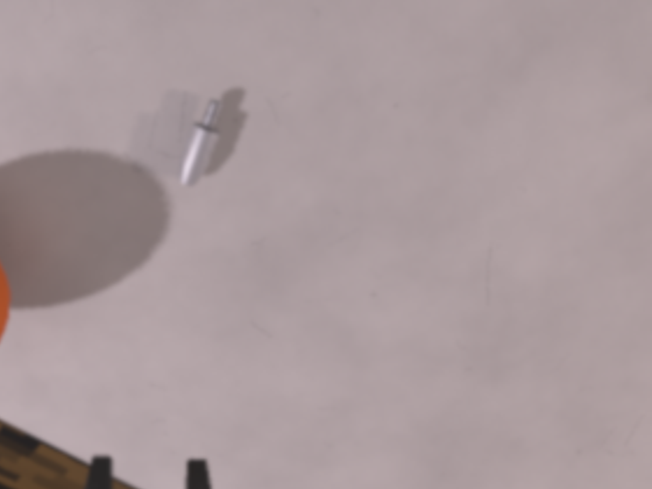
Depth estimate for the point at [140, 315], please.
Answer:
239 millimeters, roughly.
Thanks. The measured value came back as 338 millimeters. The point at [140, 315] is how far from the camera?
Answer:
The stated value is 338 millimeters.
